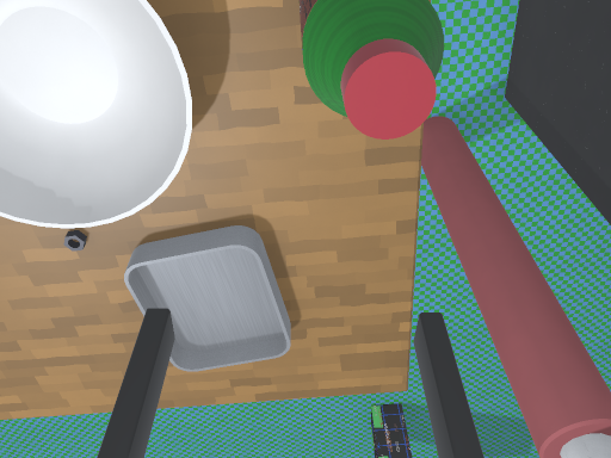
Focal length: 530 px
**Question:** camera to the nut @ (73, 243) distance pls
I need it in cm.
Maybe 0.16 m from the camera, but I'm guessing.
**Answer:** 37.2 centimetres.

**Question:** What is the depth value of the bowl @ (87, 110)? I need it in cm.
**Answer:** 31.2 centimetres.

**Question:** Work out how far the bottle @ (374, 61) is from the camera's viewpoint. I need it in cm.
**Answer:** 16.5 centimetres.

